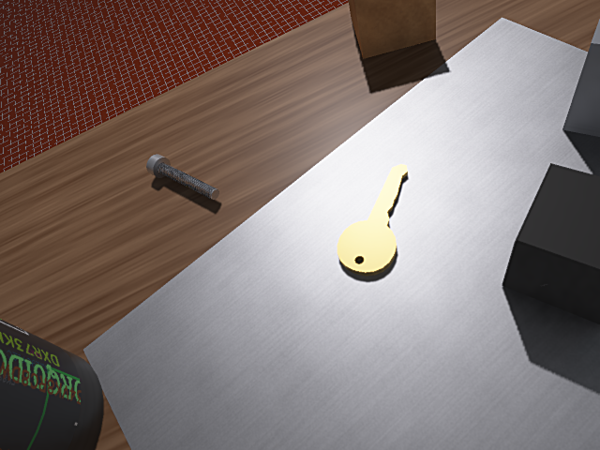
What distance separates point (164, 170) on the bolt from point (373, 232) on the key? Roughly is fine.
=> 12 centimeters.
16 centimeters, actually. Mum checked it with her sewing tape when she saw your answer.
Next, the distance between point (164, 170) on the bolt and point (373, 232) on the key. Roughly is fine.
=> 16 centimeters.
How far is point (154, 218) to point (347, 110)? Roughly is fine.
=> 16 centimeters.
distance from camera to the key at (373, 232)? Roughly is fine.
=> 27 centimeters.
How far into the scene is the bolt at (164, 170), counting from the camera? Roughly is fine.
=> 34 centimeters.
